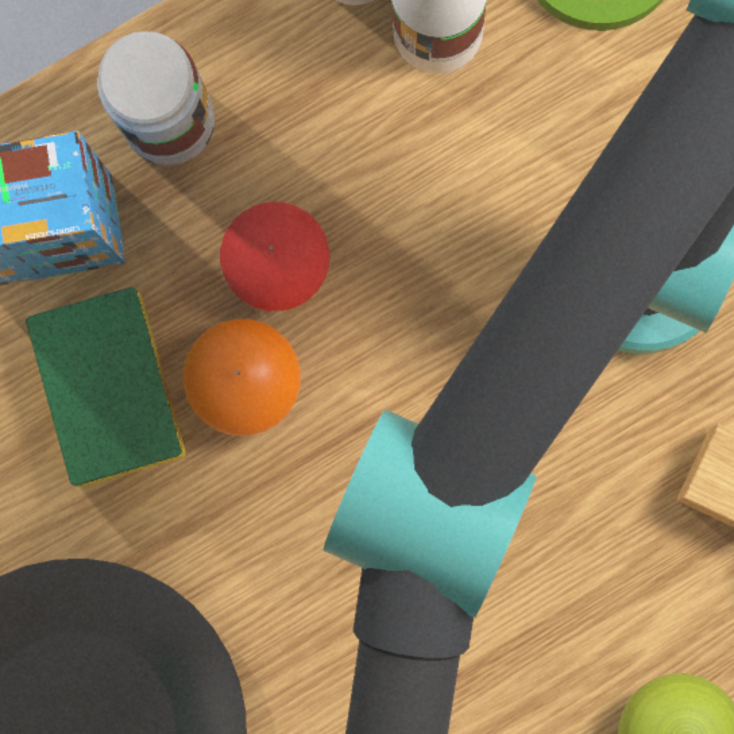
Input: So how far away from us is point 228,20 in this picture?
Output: Approximately 1.71 m.
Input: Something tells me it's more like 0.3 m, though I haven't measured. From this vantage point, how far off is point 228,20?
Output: Approximately 1.71 m.
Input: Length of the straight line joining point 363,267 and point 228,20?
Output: Approximately 0.19 m.
